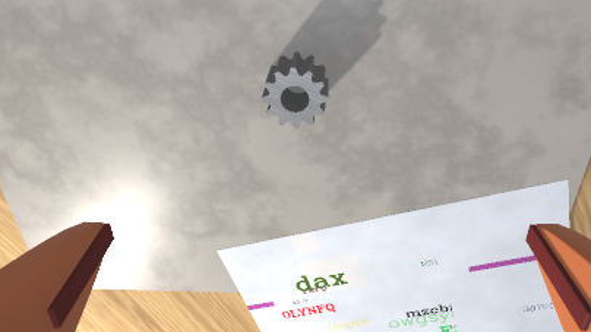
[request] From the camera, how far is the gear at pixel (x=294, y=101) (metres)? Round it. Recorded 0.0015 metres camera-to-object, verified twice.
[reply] About 0.21 metres, going by the photo. Is 0.0015 metres a typo?
